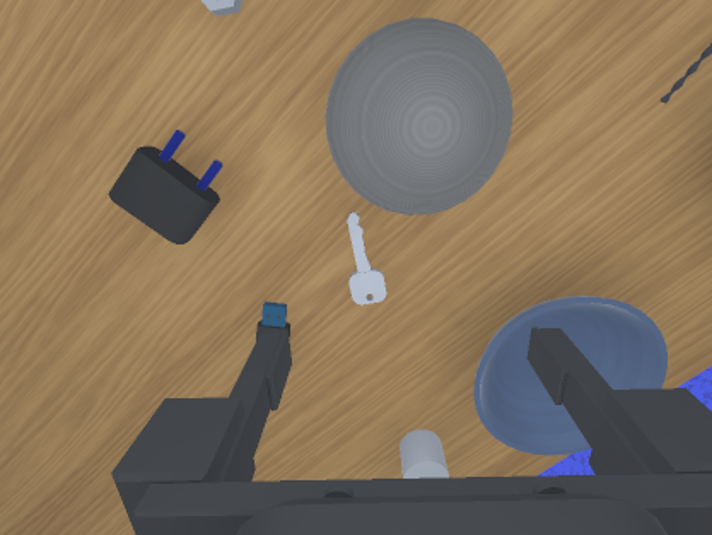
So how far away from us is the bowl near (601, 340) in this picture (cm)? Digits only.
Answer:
20
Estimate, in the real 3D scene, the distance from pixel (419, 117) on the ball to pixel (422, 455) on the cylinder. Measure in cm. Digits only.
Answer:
19.1
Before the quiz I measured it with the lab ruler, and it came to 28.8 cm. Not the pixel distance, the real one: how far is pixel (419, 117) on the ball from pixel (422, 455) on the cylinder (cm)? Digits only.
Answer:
28.8
